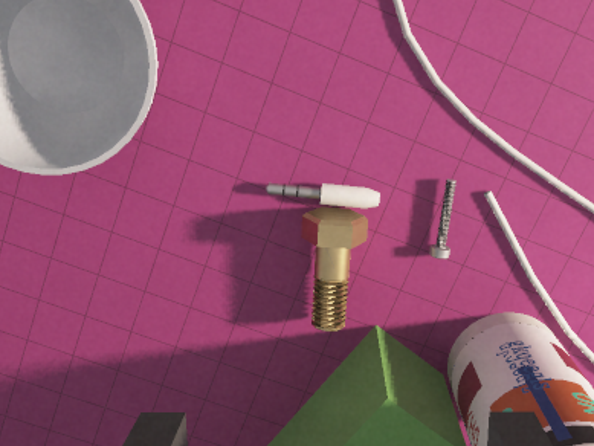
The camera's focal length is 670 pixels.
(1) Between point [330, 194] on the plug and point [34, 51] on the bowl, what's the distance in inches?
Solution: 6.7 inches
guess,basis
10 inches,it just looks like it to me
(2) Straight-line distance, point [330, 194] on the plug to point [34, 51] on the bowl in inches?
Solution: 6.7 inches
